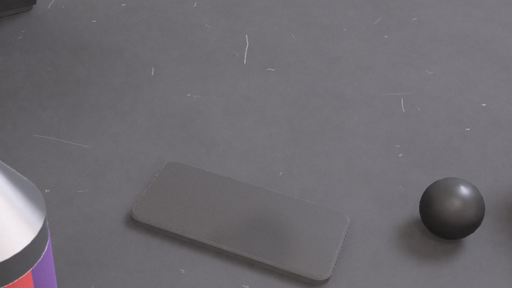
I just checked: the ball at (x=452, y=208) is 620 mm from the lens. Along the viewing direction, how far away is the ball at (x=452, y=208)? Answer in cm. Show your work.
Distance from the camera ~ 62.0 cm (from the question)
There's nothing to calculate: the depth is 62.0 cm.
